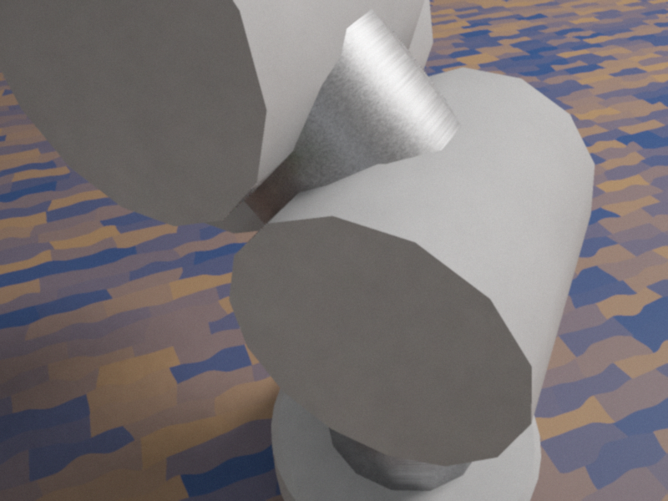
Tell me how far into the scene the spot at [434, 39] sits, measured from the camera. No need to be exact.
84 centimetres
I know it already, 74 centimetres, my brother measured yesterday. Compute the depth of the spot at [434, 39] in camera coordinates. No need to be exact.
74 centimetres
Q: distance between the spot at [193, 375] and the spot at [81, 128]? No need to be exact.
19 centimetres
